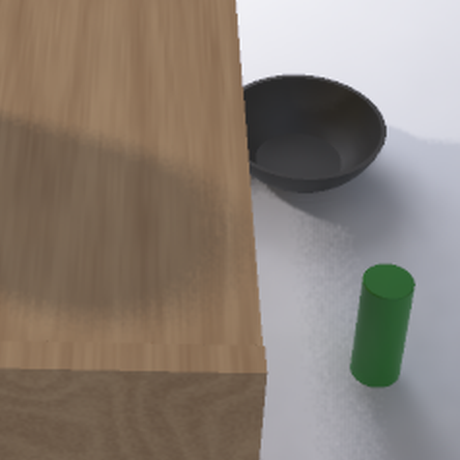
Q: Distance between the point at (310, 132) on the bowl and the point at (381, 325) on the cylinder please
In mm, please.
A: 211 mm.
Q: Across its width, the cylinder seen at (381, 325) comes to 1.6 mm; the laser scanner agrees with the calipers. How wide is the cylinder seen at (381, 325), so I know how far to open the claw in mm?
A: About 25 mm, going by the photo. Is 1.6 mm a typo?
